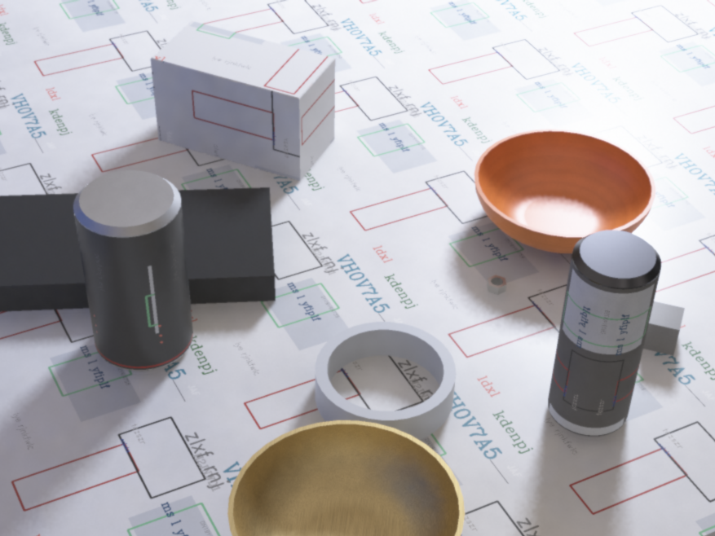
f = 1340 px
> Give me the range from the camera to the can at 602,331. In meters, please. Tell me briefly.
The depth is 0.8 meters.
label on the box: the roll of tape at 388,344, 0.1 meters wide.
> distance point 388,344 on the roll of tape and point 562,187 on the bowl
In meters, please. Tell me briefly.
It comes to 0.26 meters.
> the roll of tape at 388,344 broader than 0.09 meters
Yes.
